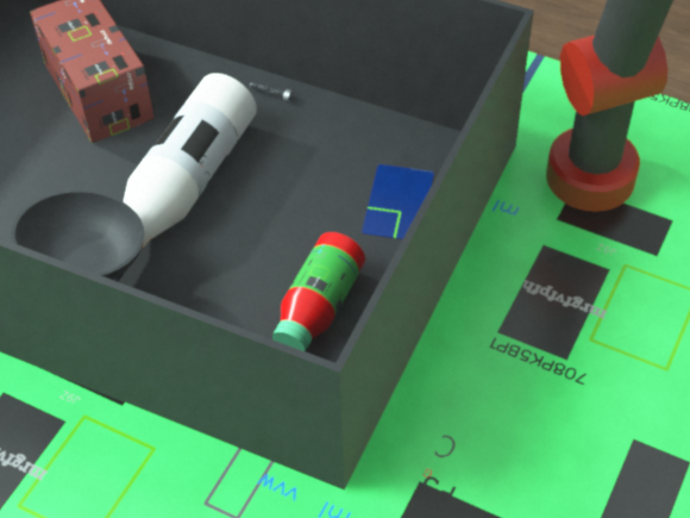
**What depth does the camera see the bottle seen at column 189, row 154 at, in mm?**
1105 mm

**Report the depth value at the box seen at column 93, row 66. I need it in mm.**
1153 mm

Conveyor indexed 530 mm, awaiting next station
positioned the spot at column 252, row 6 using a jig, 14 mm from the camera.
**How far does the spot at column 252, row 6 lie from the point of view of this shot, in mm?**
I think there's been a mix-up: it looks like 1187 mm, not 14 mm.

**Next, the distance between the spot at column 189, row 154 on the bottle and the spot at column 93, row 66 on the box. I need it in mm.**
138 mm

